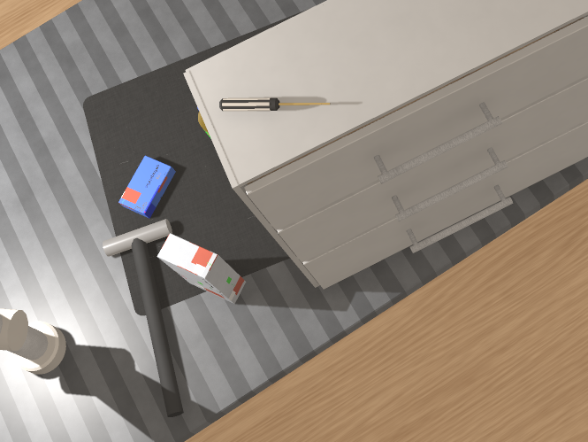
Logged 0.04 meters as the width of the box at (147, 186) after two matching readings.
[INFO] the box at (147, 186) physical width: 0.04 meters
